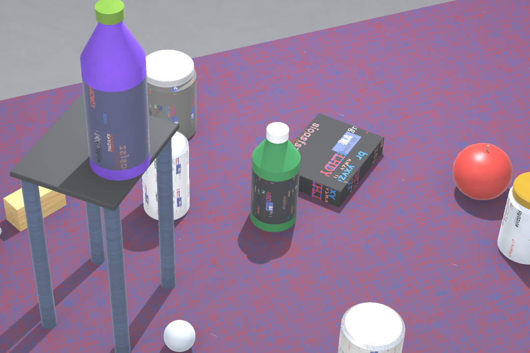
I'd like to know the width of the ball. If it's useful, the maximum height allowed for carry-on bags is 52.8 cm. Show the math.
Depth ≈ 137.5 cm
Edges: (168, 347), (190, 324)
Size in pixels = sqrt((190 - 168)^2 + (347 - 324)^2) = 32 px
Focal length ≈ 1110 px
True size = depth * size in pixels / focal length = 137.5 * 32 / 1110 = 4.0 cm
